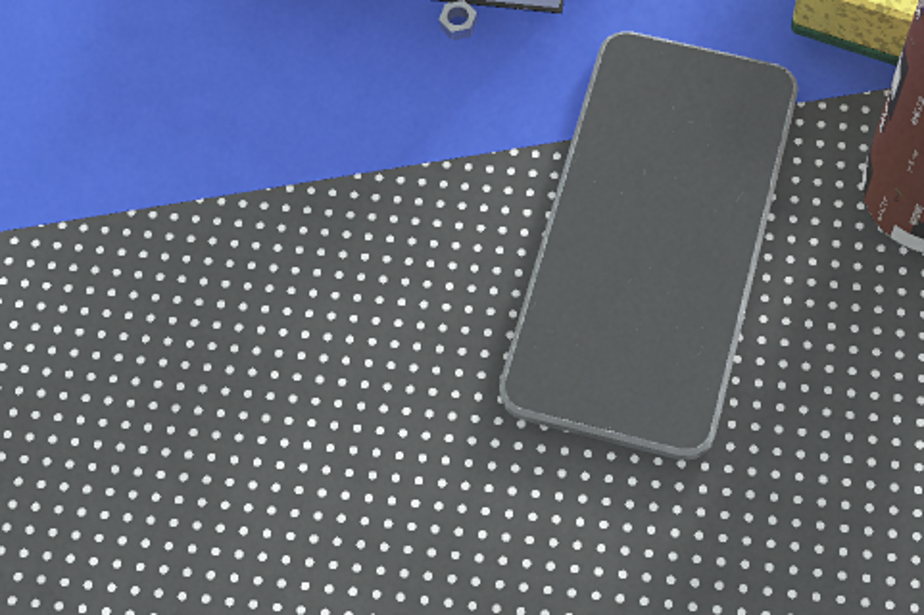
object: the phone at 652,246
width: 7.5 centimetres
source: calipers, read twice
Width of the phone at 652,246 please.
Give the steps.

Real span ≈ 7.5 cm (as stated)
Answer: 7.5 cm
